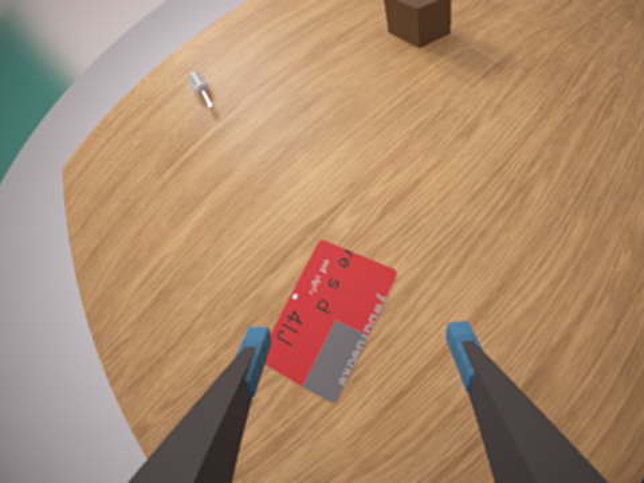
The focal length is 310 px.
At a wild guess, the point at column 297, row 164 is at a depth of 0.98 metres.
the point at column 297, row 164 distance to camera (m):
0.23
